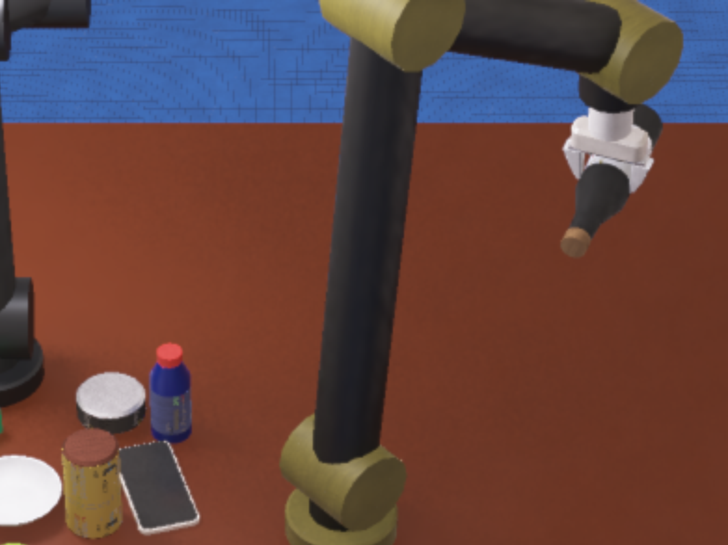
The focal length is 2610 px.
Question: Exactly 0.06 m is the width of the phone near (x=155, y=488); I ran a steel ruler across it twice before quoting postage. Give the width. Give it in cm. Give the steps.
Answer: Actual size: about 6.0 cm (from the question)
There's nothing to calculate: the width is 6.0 cm.
